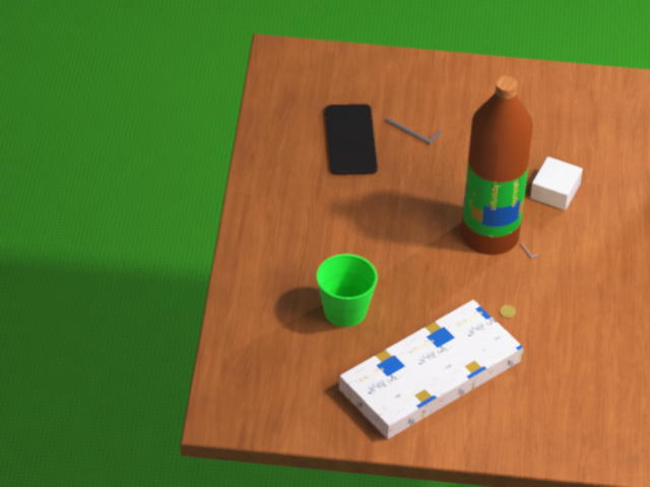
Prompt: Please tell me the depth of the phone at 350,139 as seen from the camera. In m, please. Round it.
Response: 4.1 m

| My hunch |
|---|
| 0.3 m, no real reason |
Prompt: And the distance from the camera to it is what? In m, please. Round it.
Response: 4.1 m

